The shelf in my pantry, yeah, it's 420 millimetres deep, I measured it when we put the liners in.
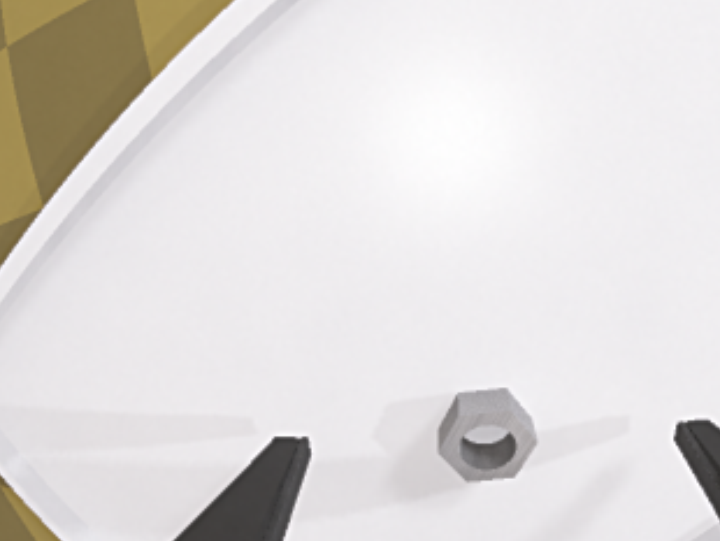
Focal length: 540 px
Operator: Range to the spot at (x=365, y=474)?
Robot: 133 millimetres
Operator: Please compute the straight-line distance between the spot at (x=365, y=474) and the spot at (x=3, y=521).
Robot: 173 millimetres
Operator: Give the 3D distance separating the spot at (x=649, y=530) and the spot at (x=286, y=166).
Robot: 138 millimetres
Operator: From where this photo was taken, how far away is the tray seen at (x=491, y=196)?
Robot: 106 millimetres
